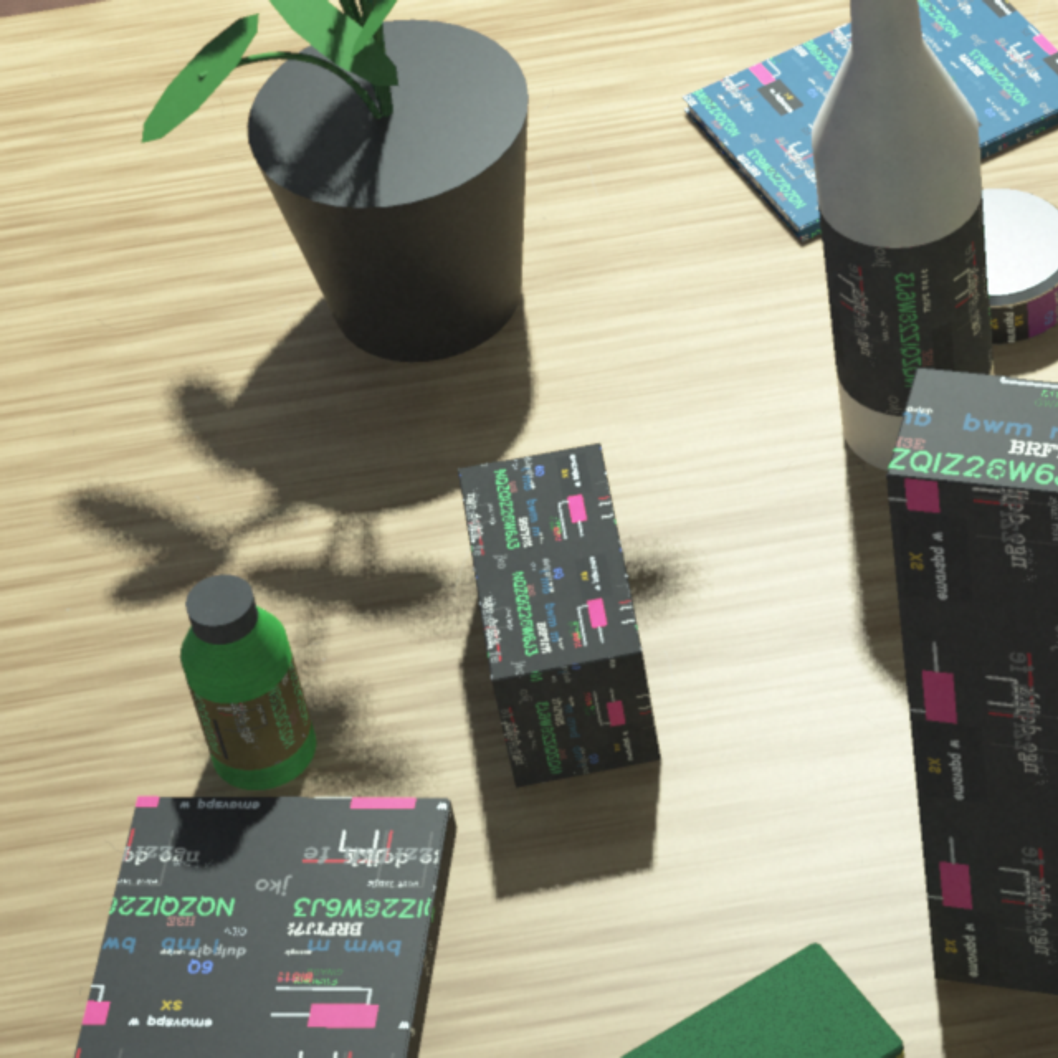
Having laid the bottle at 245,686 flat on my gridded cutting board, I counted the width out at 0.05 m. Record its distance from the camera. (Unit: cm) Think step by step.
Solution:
Real size = 5.0 cm (your figure)
Opposite edges: (193, 697), (295, 665)
Size in pixels = sqrt((295 - 193)^2 + (697 - 665)^2) = 107 px
Focal length ≈ 3660 px
Depth = focal length * real size / size in pixels = 3660 * 5.0 / 107 = 171.0 cm
